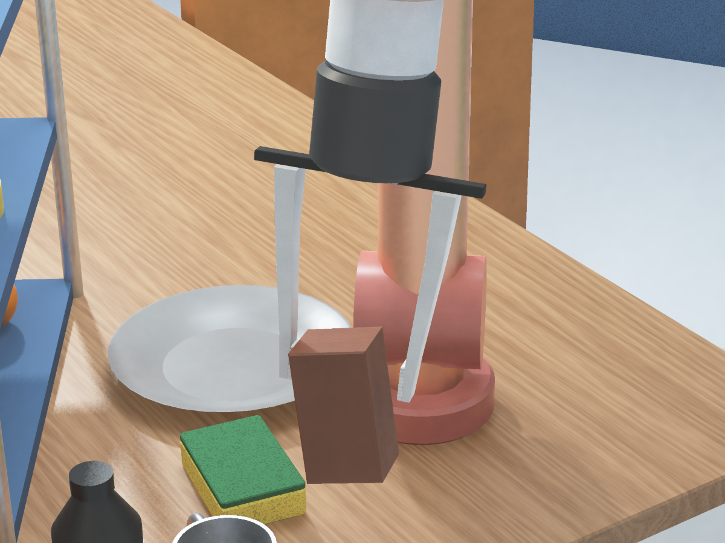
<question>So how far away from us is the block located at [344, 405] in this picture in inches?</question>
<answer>37 inches.</answer>
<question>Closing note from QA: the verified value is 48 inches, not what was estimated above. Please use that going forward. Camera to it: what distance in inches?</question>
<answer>48 inches.</answer>
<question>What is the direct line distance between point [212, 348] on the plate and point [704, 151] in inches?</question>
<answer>115 inches.</answer>
